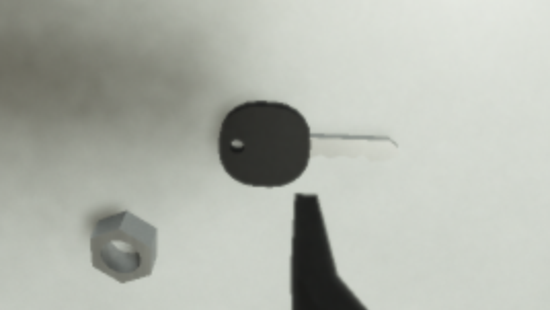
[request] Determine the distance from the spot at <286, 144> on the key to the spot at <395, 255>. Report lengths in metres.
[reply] 0.055 m.
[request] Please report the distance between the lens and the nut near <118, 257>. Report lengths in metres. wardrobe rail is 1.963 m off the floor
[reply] 0.183 m.
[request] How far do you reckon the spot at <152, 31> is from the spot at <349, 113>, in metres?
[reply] 0.058 m.
